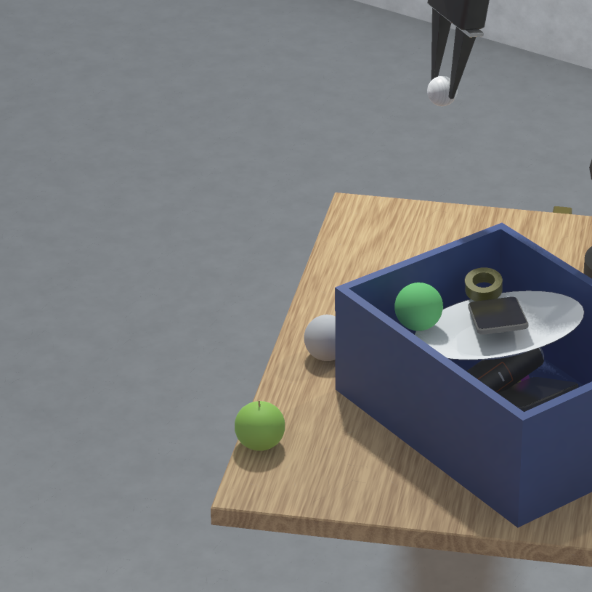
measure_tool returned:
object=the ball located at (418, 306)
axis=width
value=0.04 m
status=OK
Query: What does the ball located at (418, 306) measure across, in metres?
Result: 0.04 m
